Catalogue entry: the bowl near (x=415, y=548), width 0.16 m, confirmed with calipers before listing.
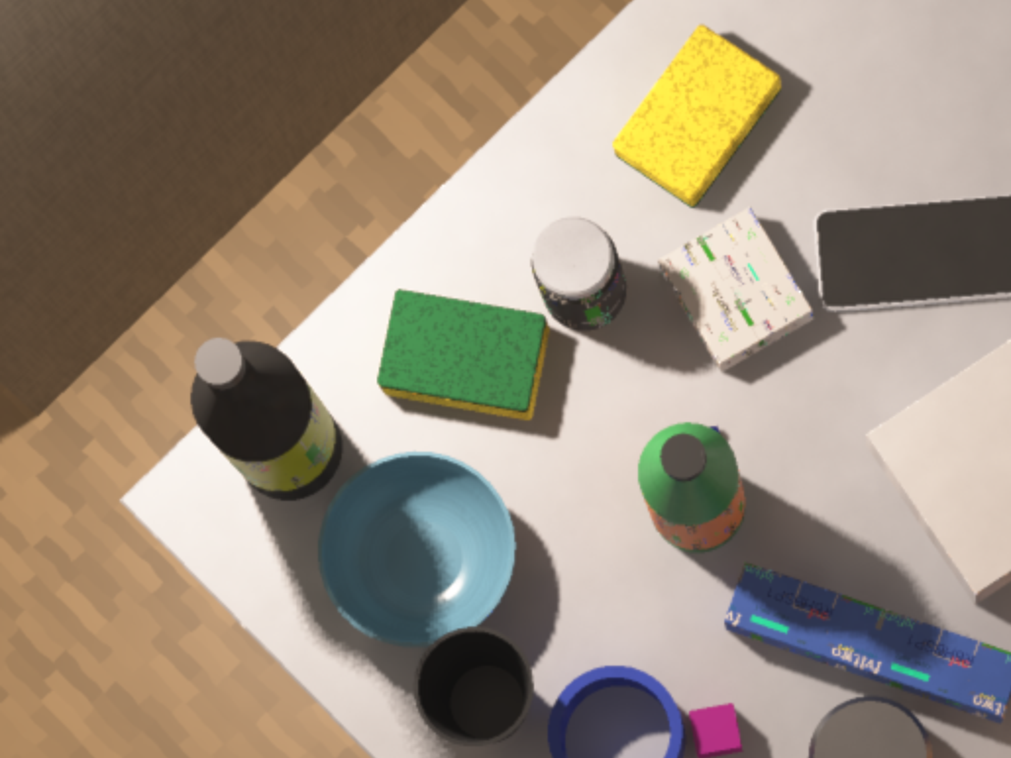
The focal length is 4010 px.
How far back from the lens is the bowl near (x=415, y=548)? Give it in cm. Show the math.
Real size ≈ 16.0 cm (your figure)
Edges: (324, 585), (505, 509)
Size in pixels = sqrt((505 - 324)^2 + (585 - 509)^2) = 196 px
Distance = focal length * real size / size in pixels = 4010 * 16.0 / 196 = 327.3 cm
